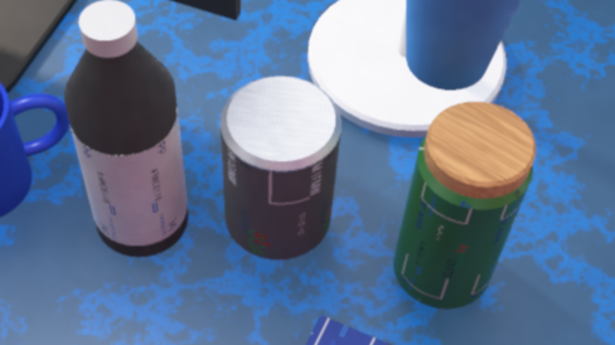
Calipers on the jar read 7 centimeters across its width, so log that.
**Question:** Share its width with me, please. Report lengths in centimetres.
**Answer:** 7 centimeters

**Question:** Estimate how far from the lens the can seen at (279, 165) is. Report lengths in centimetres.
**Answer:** 63 centimeters

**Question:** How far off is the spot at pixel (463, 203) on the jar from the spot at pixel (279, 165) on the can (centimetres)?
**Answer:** 12 centimeters

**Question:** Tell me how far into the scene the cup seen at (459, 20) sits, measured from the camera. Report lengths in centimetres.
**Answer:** 58 centimeters

